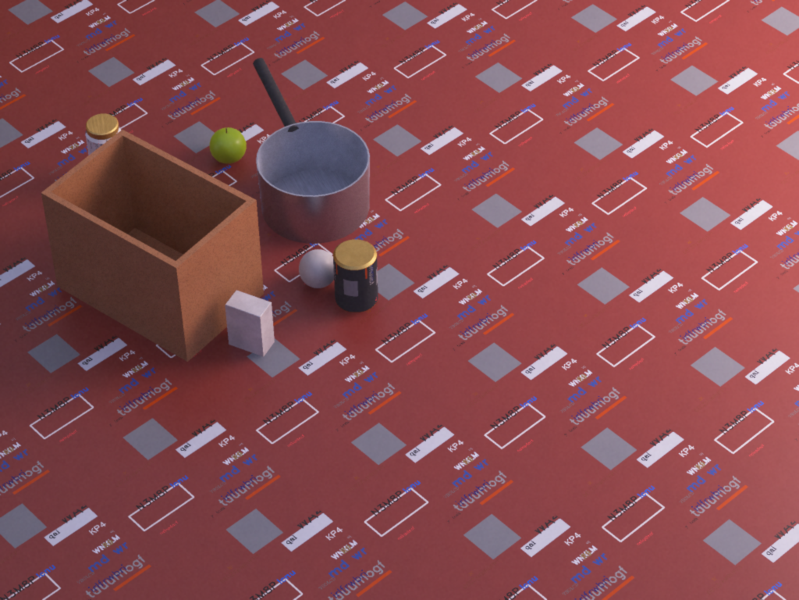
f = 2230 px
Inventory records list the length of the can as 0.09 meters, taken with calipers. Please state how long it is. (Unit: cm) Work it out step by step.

Physical span = 9.0 cm (given)
Answer: 9.0 cm
